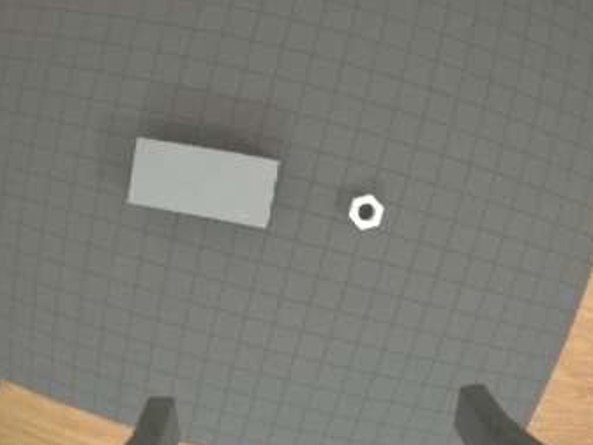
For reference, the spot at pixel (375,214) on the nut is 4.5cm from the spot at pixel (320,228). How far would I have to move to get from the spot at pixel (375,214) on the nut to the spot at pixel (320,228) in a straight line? Based on your figure, 4.5cm.
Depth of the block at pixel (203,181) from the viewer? It's 33.4cm away.
